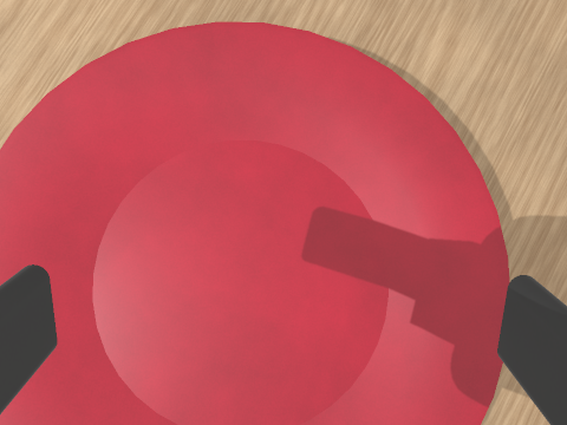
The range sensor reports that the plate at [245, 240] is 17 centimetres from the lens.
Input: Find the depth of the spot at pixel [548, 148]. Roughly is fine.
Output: About 19 centimetres
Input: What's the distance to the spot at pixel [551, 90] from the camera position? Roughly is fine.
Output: About 19 centimetres
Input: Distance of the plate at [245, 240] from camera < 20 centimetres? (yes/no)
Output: Yes
